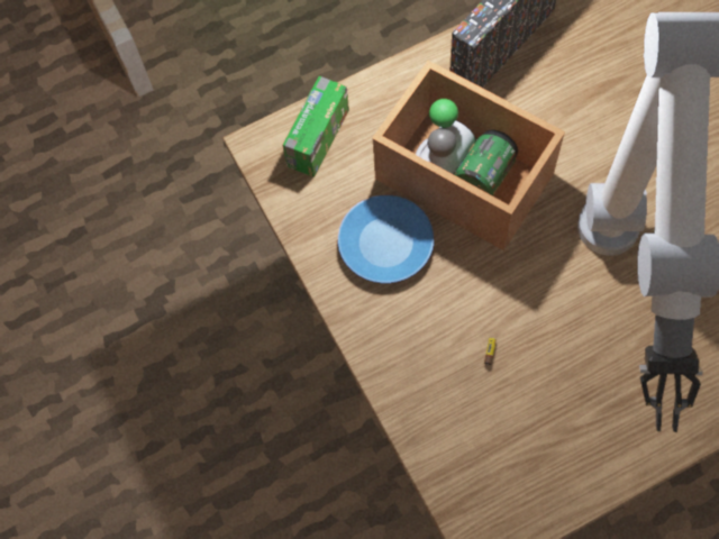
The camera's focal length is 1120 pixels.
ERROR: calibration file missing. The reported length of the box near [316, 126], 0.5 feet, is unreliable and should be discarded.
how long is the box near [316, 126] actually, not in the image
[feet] Around 0.6 feet
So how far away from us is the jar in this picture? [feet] Around 7 feet
